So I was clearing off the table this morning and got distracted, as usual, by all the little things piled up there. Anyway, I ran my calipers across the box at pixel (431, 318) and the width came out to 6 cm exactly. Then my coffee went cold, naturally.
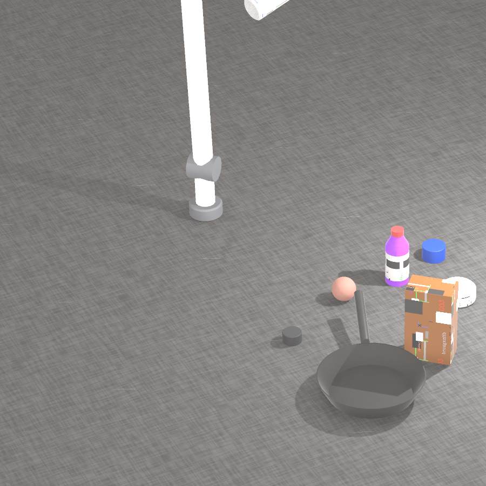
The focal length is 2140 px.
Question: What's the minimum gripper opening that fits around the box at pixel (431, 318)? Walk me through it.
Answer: True span ≈ 6.0 cm, as given
So the width is 6.0 cm.
